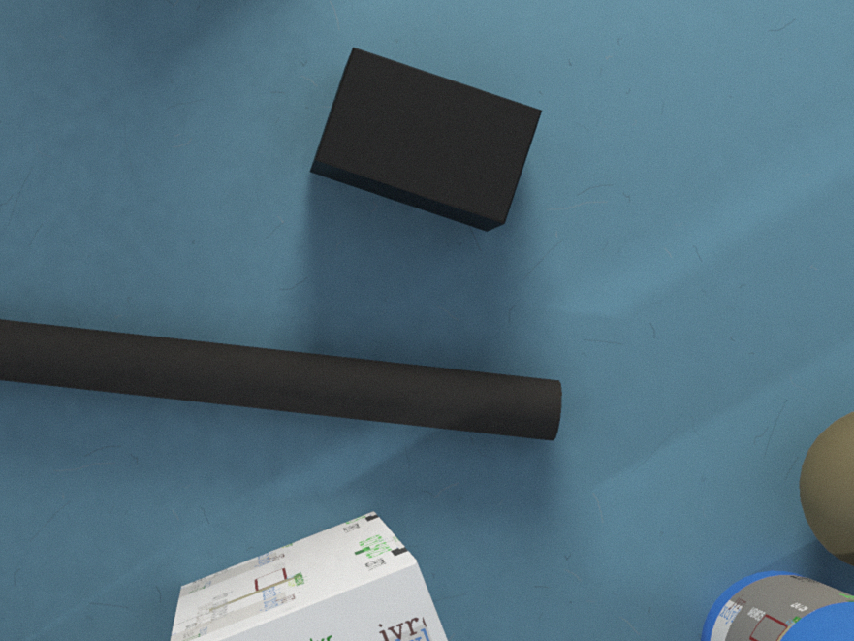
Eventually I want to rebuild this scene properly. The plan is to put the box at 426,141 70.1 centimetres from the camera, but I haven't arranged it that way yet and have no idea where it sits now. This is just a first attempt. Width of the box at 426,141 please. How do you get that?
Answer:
Distance ≈ 77.0 cm
Endpoints: (405, 203), (447, 79)
Size in the image = sqrt((447 - 405)^2 + (203 - 79)^2) = 131 px
Focal length ≈ 1930 px
Actual size = distance * size in the image / focal length = 77.0 * 131 / 1930 = 5.2 cm
